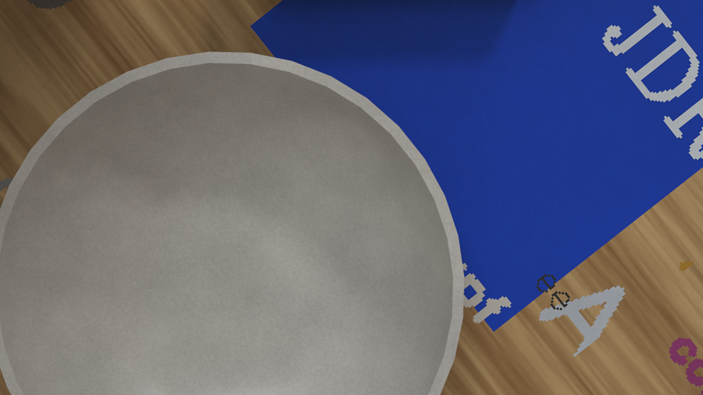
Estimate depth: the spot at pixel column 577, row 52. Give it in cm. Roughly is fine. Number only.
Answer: 24
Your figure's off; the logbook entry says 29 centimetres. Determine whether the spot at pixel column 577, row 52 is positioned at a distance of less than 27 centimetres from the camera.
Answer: no
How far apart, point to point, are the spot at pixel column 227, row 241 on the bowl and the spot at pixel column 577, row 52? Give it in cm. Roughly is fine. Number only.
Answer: 15
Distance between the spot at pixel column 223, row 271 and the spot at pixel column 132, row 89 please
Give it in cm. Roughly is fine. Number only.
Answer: 7
